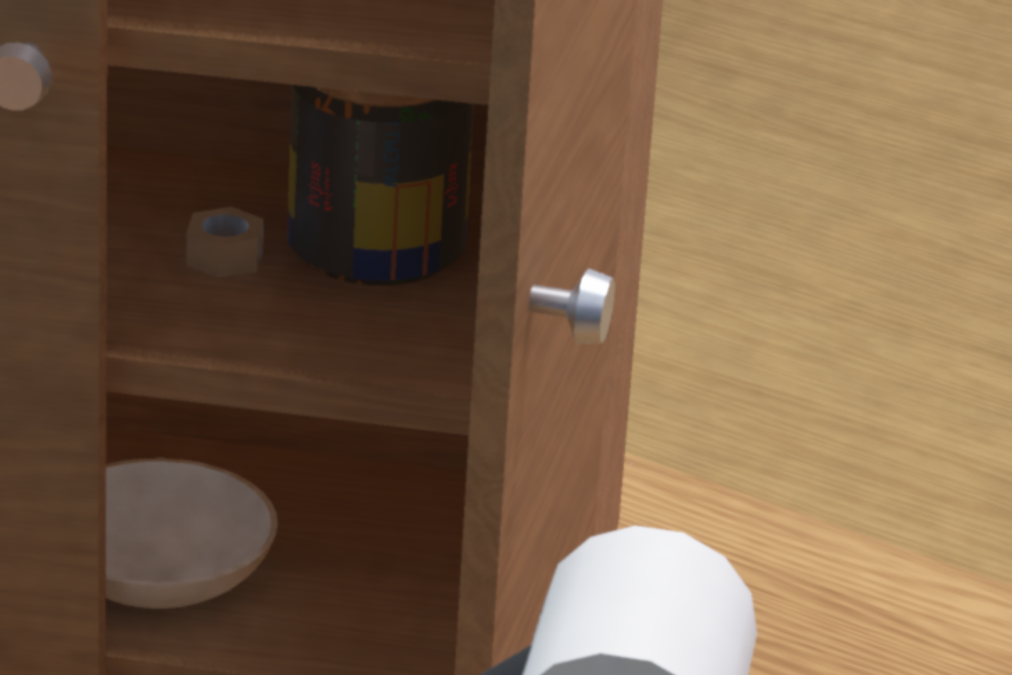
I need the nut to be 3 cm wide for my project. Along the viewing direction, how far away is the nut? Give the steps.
Physical size ≈ 3.3 cm
Endpoints: (187, 242), (262, 242)
Size in the image = 262 - 187 = 75 px
Focal length ≈ 3940 px
Distance from the camera = focal length · physical size / size in the image = 3940 · 3.3 / 75 = 173.4 cm
